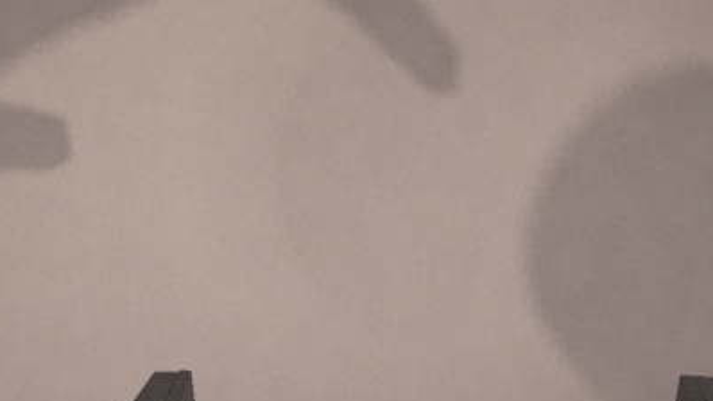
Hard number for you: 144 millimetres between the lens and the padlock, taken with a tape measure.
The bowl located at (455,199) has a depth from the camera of 183 millimetres.
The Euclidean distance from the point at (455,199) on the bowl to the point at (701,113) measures 53 millimetres.
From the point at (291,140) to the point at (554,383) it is 83 millimetres.
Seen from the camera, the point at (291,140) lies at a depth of 182 millimetres.
